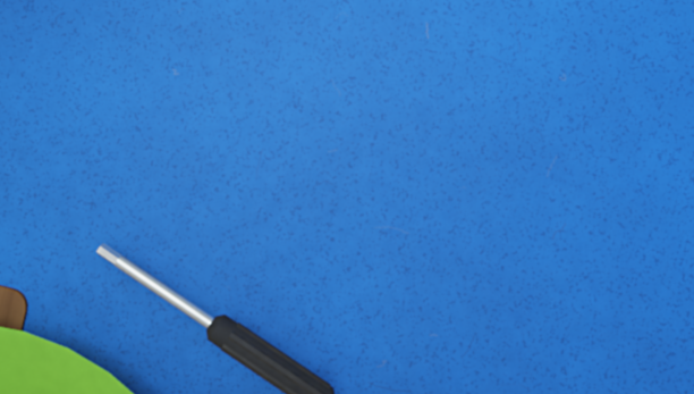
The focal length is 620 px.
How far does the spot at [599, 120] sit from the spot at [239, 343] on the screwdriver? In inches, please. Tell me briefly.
It's about 7.3 inches.
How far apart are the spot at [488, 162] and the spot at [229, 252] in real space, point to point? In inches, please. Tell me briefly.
My estimate is 4.8 inches.
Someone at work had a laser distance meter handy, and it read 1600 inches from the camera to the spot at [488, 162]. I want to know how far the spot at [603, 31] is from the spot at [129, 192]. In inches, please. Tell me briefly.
They're about 8.9 inches apart.
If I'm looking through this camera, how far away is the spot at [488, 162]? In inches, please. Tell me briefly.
I think there's been a mix-up: it looks like 11.1 inches, not 1600 inches.
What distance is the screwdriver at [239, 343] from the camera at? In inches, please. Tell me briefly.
Estimated at 10.6 inches.
